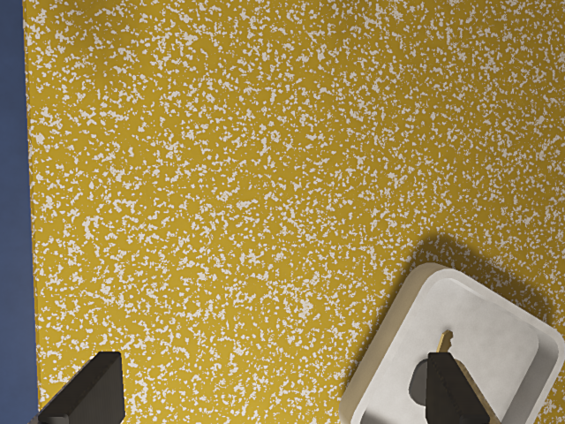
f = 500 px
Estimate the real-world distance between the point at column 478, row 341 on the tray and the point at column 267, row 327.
12.7 cm.
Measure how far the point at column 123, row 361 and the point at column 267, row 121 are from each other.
14 cm.
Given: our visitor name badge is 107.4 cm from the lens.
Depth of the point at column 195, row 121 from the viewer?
25.1 cm.
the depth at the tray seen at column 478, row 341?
29 cm.
